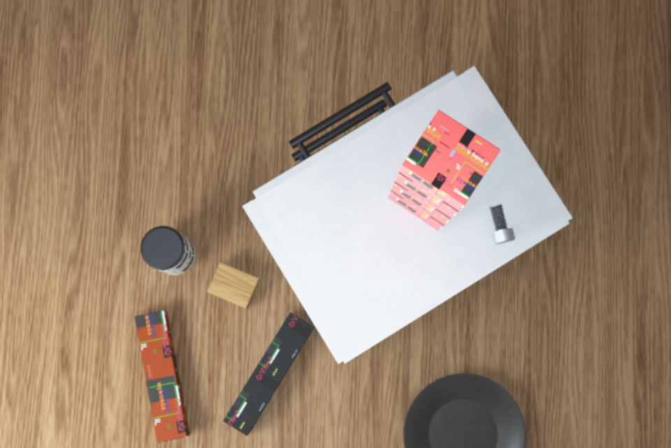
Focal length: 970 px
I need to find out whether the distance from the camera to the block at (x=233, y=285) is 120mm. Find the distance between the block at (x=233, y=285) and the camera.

roughly 1516mm

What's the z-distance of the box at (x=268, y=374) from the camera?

roughly 1495mm

